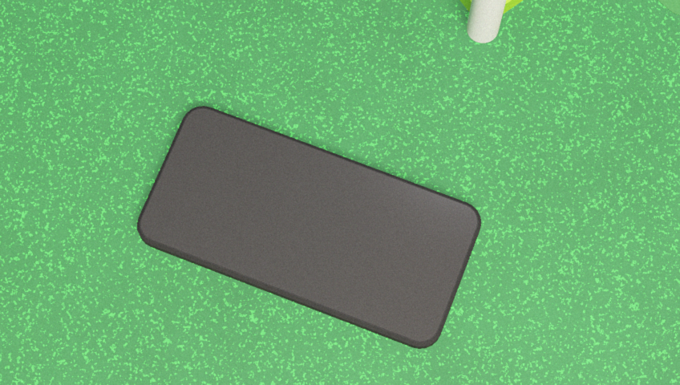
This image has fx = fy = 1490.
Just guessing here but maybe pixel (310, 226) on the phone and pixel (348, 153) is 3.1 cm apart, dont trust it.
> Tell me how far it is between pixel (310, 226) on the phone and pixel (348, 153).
~4.1 cm
